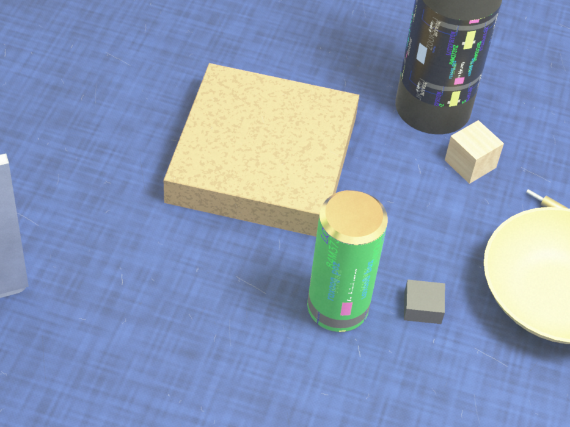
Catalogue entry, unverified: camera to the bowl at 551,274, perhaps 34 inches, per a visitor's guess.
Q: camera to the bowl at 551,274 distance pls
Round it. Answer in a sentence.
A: The camera is separated from the bowl at 551,274 by 41 inches.
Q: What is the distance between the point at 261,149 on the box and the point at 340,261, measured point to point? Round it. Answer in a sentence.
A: Taking depth into account, the point at 261,149 on the box and the point at 340,261 are 8 inches apart.
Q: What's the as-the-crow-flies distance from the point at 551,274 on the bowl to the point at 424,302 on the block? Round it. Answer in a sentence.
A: In the real scene, the point at 551,274 on the bowl and the point at 424,302 on the block are separated by 5 inches, point to point.
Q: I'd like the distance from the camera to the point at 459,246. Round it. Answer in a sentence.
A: The depth at the point at 459,246 is 42 inches.
